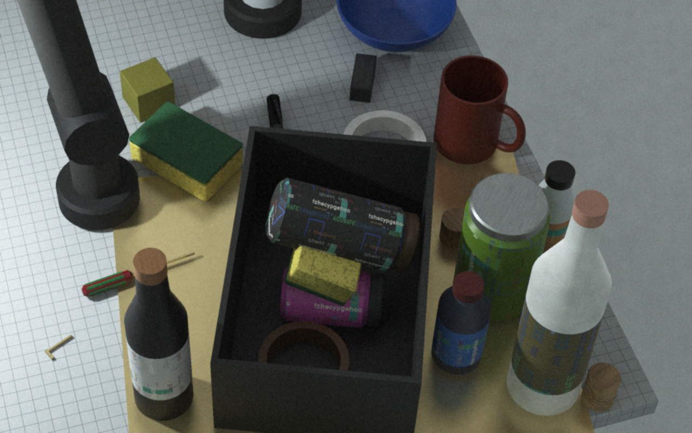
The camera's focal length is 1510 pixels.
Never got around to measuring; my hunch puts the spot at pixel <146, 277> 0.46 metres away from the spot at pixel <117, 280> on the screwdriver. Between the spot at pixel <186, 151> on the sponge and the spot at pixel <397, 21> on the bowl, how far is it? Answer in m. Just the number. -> 0.35
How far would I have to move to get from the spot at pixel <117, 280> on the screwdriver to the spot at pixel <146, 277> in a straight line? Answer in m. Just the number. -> 0.27
